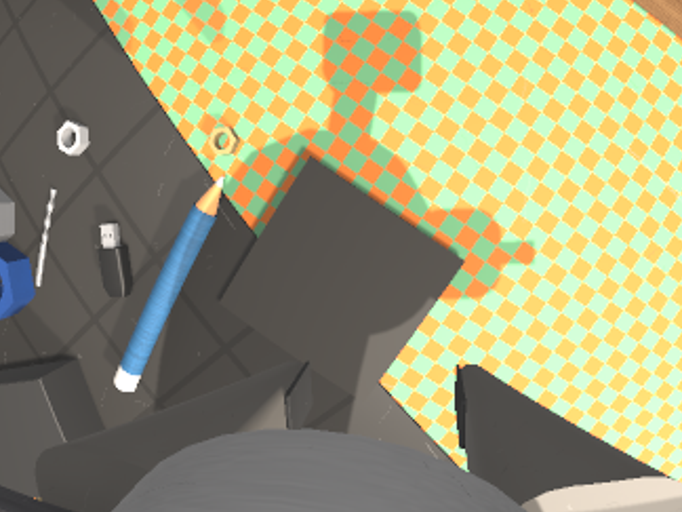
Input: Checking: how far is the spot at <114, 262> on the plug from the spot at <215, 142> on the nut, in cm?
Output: 8.2 centimeters
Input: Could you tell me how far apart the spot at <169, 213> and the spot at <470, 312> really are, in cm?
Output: 15.7 centimeters
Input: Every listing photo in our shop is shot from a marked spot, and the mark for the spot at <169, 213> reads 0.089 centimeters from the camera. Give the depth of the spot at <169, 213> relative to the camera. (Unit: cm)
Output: Roughly 26.1 centimeters. The 0.089 centimeters figure must have the wrong number or unit.
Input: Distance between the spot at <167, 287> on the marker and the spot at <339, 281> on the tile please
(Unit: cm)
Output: 8.6 centimeters
